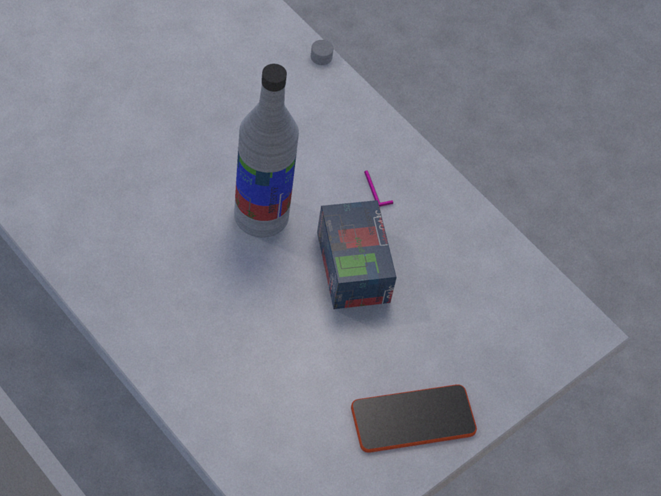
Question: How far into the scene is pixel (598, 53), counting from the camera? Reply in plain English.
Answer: Pixel (598, 53) has a depth from the camera of 10.8ft.

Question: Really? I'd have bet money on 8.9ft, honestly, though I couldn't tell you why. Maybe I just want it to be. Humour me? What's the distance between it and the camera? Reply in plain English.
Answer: The depth of pixel (598, 53) is 10.8ft.

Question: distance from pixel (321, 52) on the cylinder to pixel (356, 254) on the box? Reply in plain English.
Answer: The direct distance between pixel (321, 52) on the cylinder and pixel (356, 254) on the box works out to 1.3ft.

